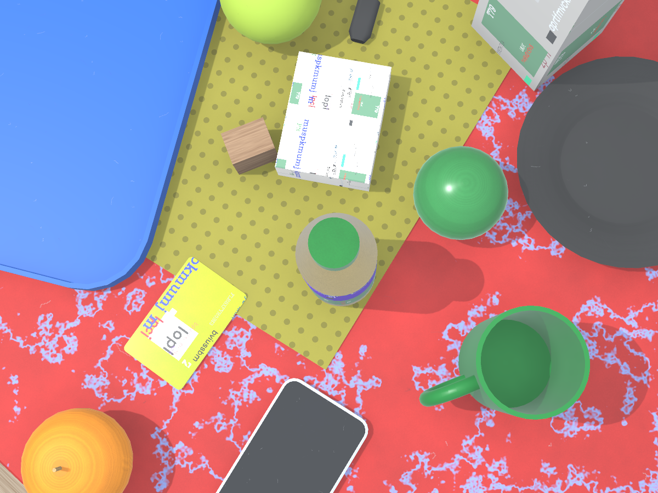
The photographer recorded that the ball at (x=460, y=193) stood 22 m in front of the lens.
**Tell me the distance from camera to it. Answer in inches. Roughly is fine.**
22 m can't be right. It looks like about 22 in.

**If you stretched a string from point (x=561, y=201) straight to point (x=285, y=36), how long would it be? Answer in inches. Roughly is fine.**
~9 in

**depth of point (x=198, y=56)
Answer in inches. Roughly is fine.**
It's about 25 in away.

